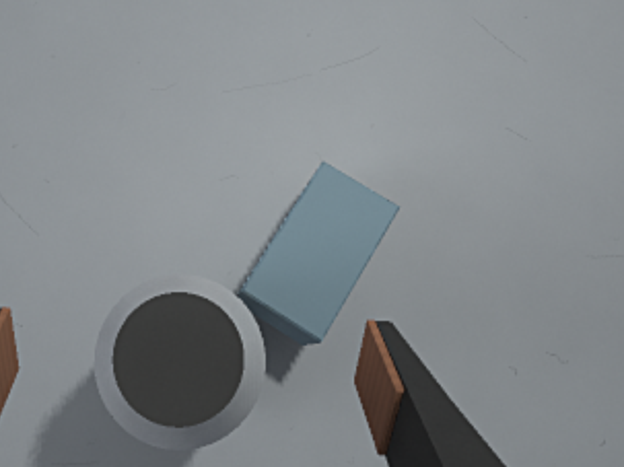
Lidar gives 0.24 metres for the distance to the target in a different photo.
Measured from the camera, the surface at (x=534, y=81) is 0.296 metres away.
